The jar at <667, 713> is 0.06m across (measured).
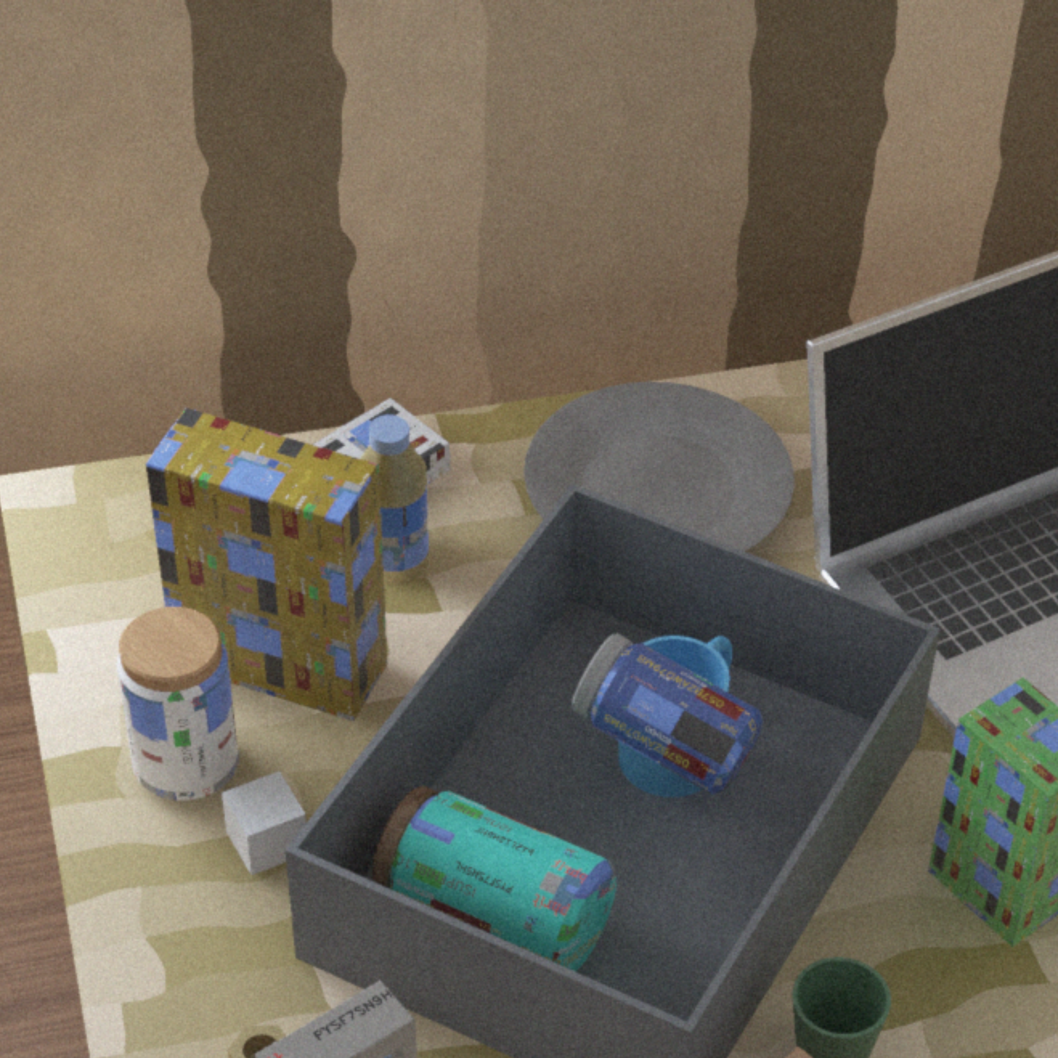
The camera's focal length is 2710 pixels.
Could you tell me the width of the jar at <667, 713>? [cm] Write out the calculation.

True size = 6.0 cm, as given
No estimate is needed, so the answer is 6.0 cm.
